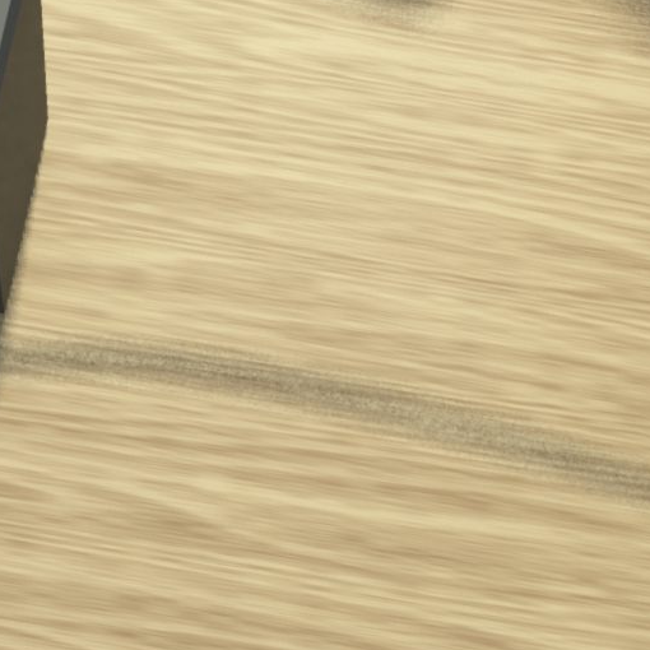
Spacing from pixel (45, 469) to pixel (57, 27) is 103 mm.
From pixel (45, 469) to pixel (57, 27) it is 103 mm.
